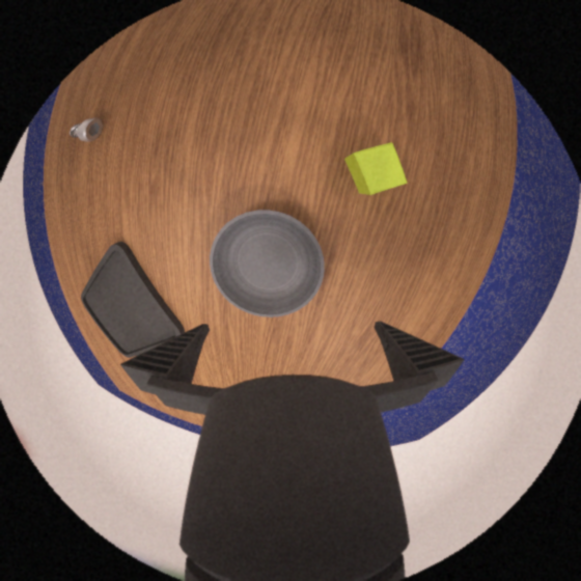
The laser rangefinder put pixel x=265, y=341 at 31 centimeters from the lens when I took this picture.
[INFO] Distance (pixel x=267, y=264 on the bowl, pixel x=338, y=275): 9 centimeters
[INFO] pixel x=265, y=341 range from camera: 31 centimeters
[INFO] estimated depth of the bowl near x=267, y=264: 23 centimeters
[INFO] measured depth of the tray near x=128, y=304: 29 centimeters
